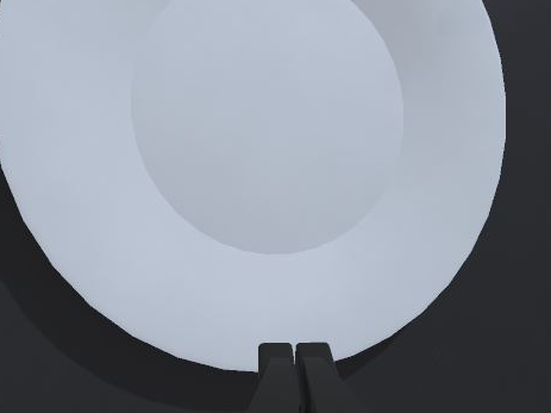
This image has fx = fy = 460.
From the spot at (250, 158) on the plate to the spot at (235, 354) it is 9.4 cm.
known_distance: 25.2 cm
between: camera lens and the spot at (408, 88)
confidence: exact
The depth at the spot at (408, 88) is 25.2 cm.
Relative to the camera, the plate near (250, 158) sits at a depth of 22.5 cm.
